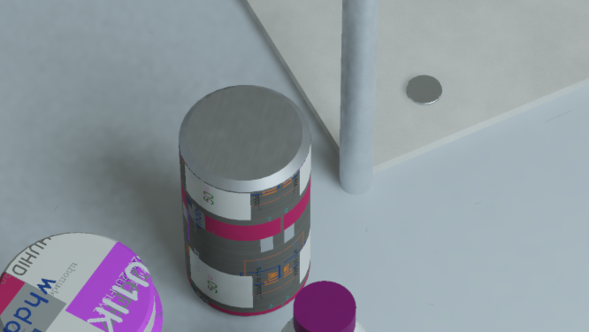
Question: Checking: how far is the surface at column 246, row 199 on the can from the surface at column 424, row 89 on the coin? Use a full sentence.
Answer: Between the surface at column 246, row 199 on the can and the surface at column 424, row 89 on the coin, the distance is 20 centimeters.

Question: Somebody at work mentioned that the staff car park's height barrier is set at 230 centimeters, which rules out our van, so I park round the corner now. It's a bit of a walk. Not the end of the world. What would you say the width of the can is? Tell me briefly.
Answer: Width-wise, the can comes in at 6 centimeters.

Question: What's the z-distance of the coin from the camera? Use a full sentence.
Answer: In camera coordinates, the coin has a depth of 155 centimeters.

